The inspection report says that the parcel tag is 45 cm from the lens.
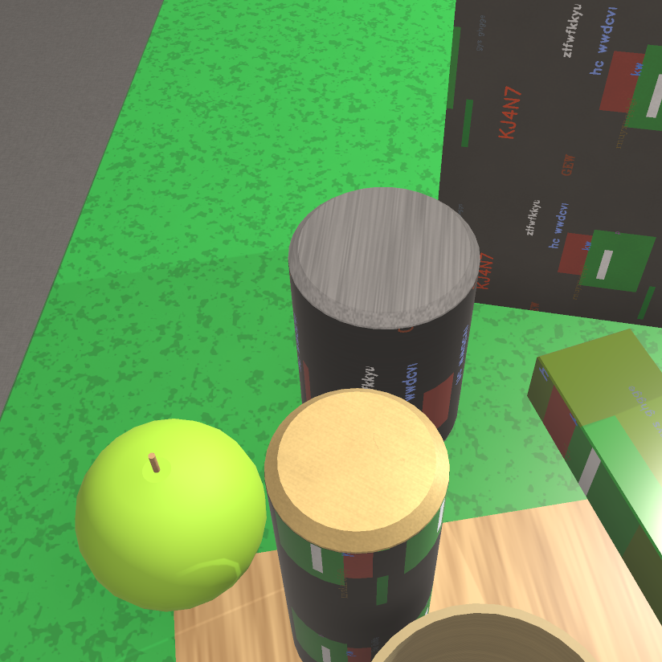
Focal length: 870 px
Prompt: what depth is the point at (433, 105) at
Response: roughly 56.1 cm

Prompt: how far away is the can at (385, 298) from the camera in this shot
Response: roughly 31.7 cm

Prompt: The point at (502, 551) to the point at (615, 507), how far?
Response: roughly 5.1 cm

